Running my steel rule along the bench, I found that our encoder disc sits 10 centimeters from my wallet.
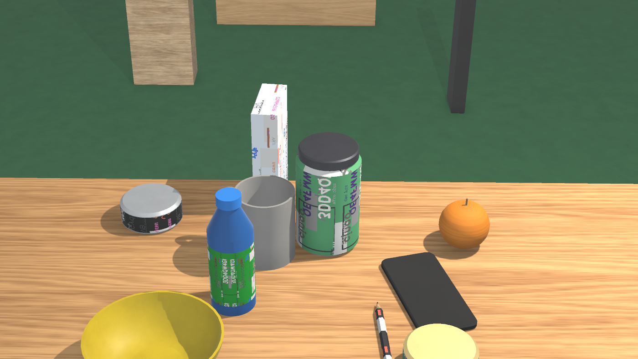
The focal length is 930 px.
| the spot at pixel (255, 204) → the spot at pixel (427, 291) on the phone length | 25.9 centimeters |
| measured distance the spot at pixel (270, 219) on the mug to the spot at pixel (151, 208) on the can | 19.5 centimeters |
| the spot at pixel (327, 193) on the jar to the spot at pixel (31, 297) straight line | 39.3 centimeters |
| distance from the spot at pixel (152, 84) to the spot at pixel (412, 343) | 291.7 centimeters |
